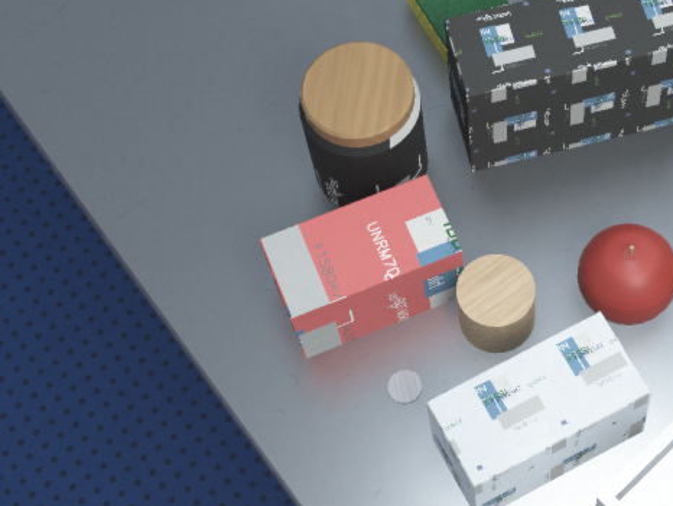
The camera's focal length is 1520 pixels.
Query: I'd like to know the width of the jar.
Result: 79 millimeters.
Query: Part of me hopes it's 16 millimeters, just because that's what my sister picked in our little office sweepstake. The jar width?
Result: 79 millimeters.
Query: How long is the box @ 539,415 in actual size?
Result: 135 millimeters.
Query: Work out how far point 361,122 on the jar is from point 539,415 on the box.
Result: 222 millimeters.
